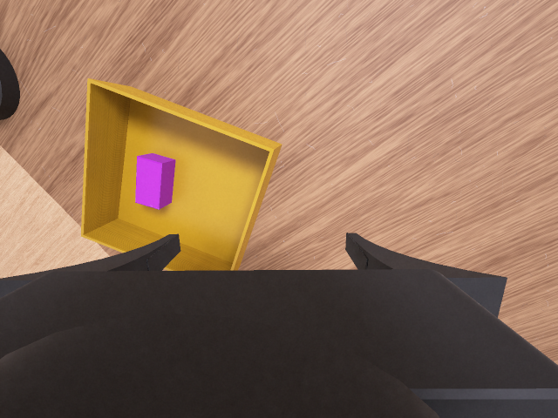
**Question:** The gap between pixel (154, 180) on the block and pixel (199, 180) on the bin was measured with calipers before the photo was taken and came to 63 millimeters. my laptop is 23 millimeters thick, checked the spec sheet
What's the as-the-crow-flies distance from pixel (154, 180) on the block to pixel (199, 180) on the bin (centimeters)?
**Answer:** The segment joining pixel (154, 180) on the block and pixel (199, 180) on the bin has a length of 6.3 cm.

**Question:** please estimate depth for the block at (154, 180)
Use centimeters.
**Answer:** In camera coordinates, the block at (154, 180) has a depth of 35.2 cm.

